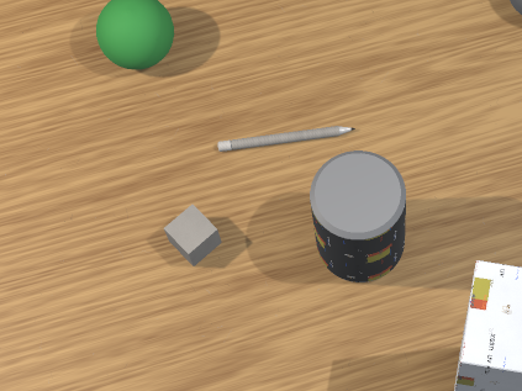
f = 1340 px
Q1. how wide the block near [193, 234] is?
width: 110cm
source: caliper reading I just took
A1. About 3.4cm, going by the photo. Is 110cm a typo?

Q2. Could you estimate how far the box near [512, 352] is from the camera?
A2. 87.7cm

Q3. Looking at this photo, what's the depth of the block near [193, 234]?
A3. 109.9cm

